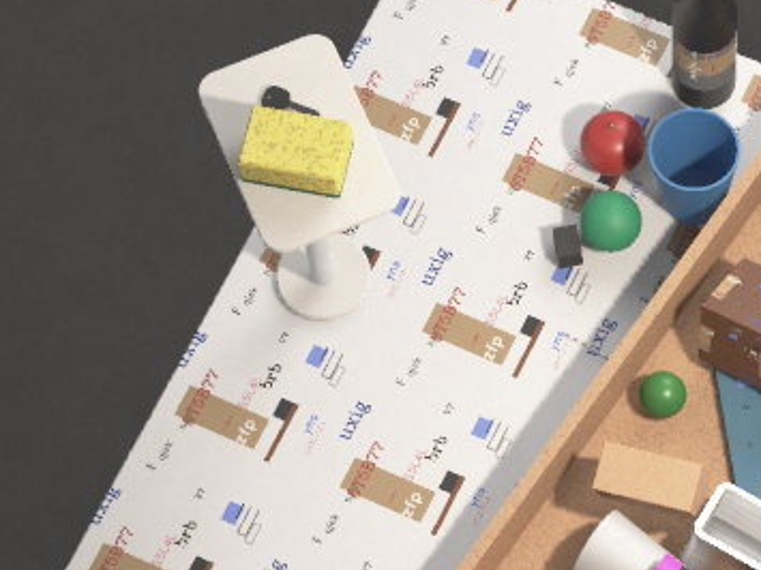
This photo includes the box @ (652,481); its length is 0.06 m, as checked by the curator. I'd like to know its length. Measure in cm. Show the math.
Physical size ≈ 6.0 cm (as stated)
So the length is 6.0 cm.
